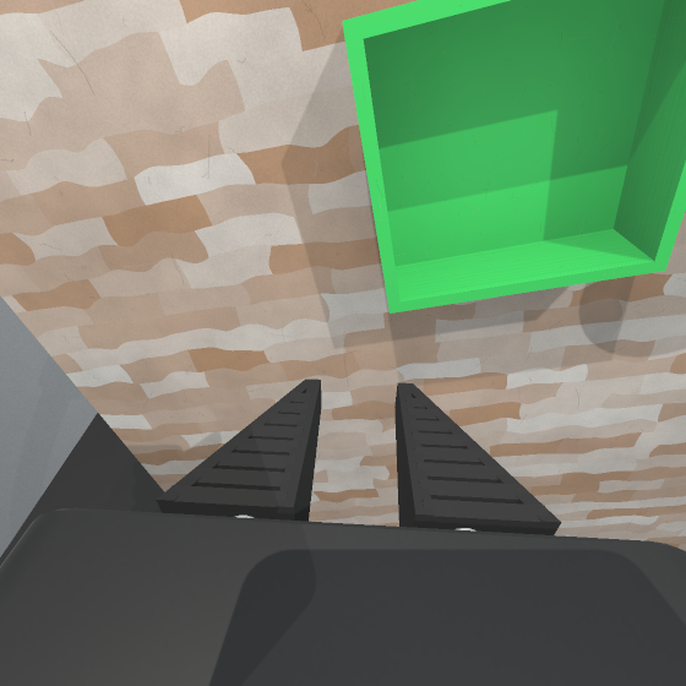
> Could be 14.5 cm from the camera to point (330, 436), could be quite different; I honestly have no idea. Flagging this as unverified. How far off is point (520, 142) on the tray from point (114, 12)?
approx 15.9 cm
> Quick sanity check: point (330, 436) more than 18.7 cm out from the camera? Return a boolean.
true
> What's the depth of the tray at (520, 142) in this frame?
16.1 cm.
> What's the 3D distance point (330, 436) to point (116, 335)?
About 15.4 cm, straight-line.
